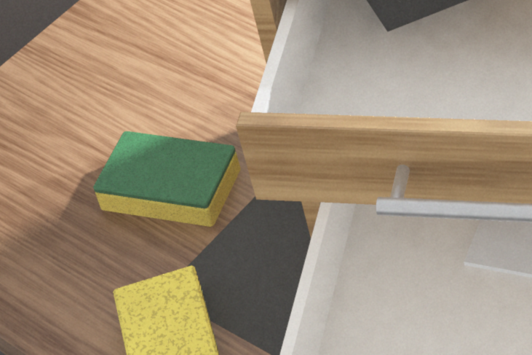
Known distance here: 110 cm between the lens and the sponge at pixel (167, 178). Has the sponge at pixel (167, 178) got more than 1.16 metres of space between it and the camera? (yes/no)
no
